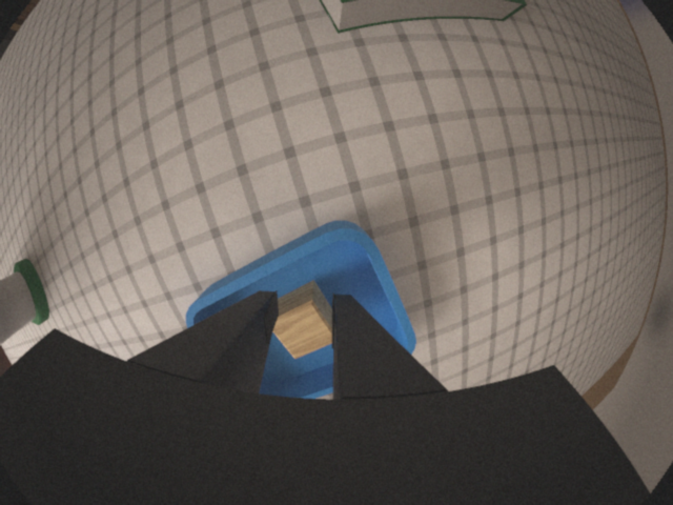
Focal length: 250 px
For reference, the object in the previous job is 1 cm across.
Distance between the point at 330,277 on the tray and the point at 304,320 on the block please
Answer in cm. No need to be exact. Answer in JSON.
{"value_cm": 4}
